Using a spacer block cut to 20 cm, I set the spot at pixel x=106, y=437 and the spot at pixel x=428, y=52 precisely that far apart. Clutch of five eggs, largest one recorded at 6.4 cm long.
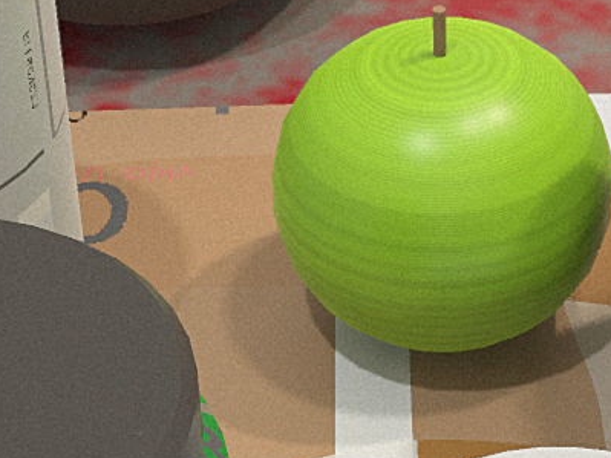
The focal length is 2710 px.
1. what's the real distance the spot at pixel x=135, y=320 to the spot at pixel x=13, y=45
13.1 cm
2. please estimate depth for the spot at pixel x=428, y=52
55.5 cm
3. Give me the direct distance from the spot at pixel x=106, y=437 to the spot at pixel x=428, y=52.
20 cm
